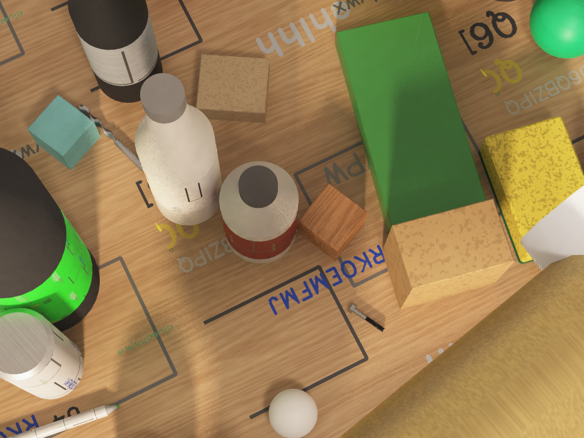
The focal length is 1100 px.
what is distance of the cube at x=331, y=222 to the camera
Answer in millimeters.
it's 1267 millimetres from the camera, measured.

1267 millimetres

